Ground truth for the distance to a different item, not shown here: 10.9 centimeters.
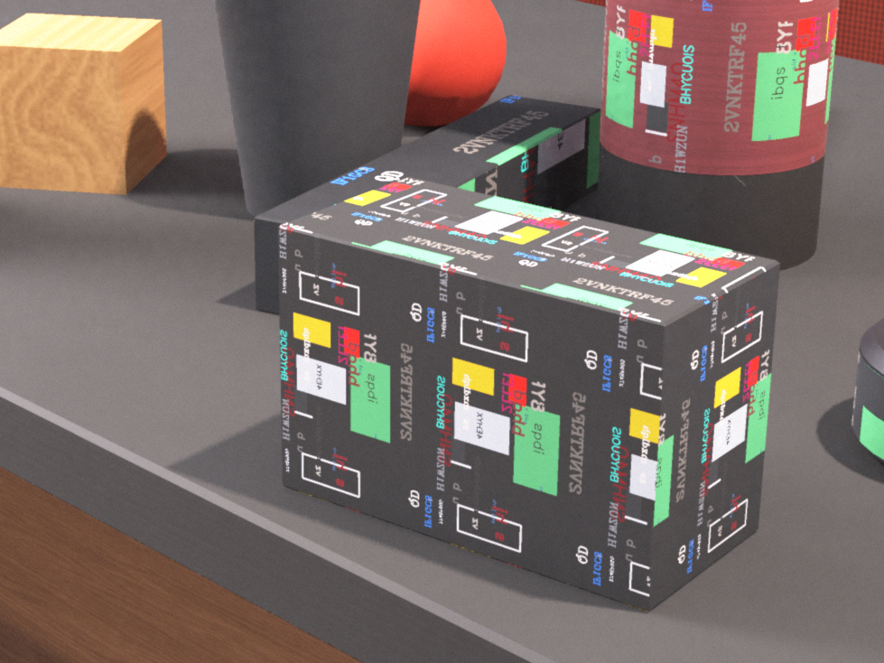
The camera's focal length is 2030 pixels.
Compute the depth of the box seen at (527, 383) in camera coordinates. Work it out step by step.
Real size ≈ 13.9 cm
Edges: (280, 337), (764, 448)
Size in the image = √((764 − 280)² + (448 − 337)²) = 497 px
Depth = focal length × real size ÷ size in the image = 2030 × 13.9 ÷ 497 = 56.8 cm
